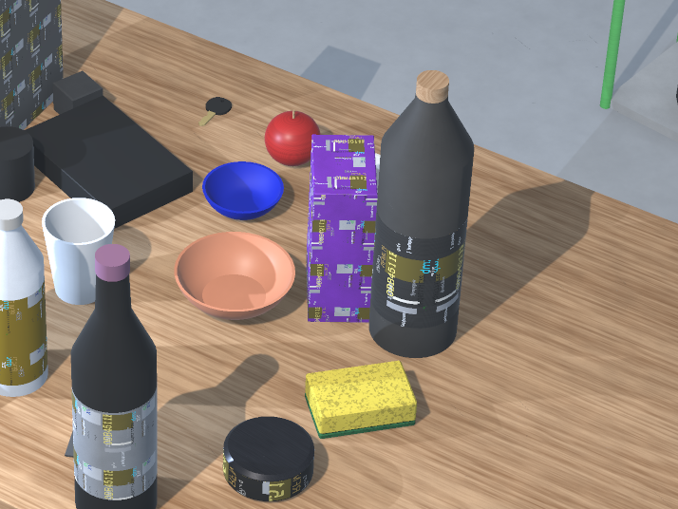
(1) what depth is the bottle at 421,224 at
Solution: approximately 2.53 m
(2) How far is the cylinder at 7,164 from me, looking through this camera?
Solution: approximately 2.76 m
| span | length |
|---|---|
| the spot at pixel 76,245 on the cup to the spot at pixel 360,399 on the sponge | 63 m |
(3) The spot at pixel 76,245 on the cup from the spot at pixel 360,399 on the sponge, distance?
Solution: I think there's been a mix-up: it looks like 0.32 m, not 63 m.
